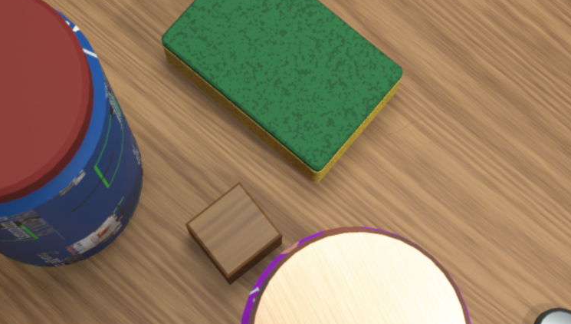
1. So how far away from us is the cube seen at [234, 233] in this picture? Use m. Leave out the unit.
0.53
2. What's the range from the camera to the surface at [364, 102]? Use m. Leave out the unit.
0.54
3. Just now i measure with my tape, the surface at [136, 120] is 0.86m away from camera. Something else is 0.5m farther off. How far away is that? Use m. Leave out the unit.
1.36
